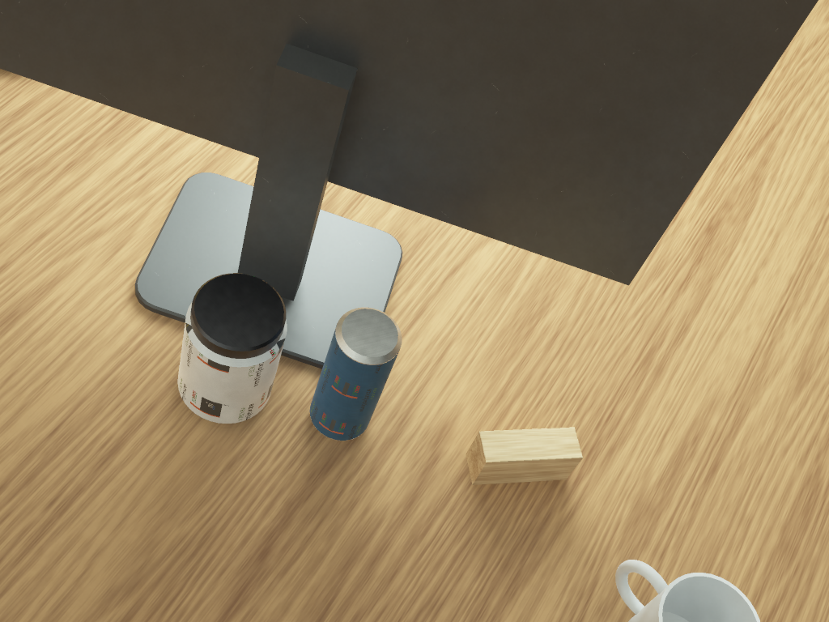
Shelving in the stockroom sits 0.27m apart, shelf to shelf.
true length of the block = 0.097m
